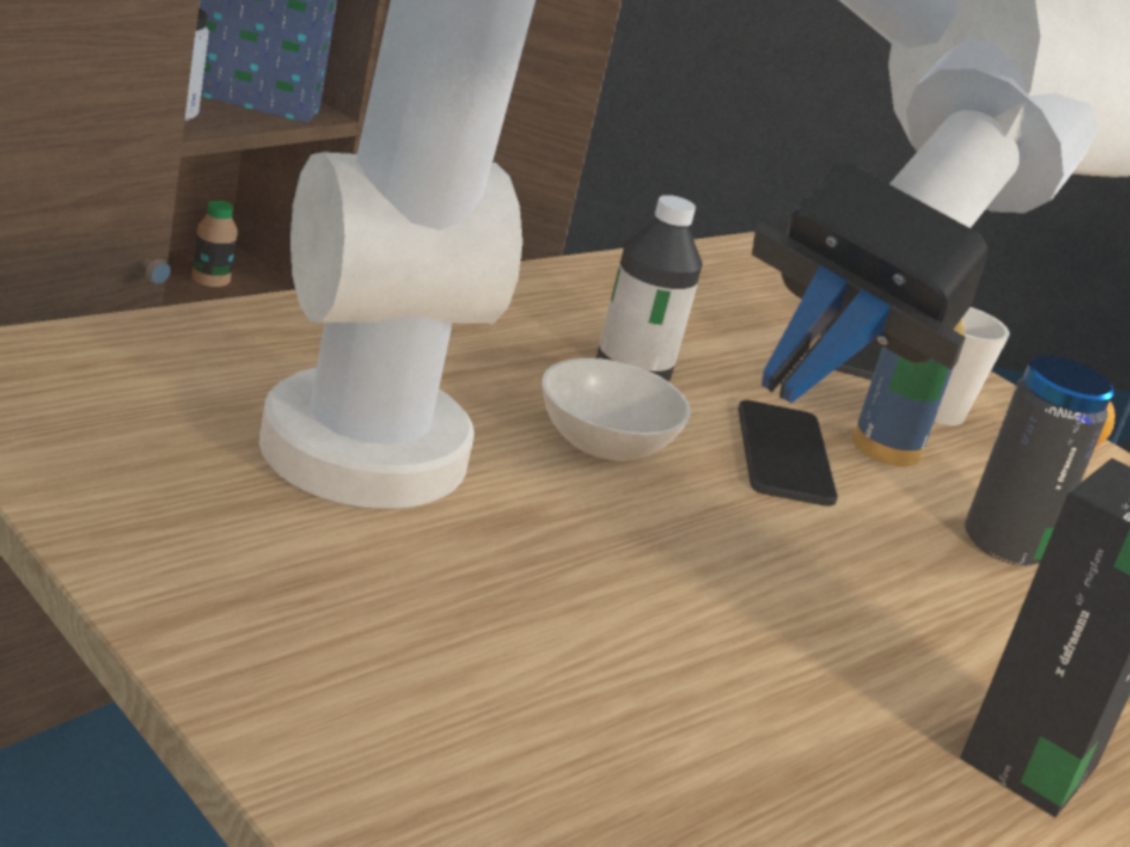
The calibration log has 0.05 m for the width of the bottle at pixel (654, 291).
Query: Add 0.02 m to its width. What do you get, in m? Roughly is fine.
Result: 0.07
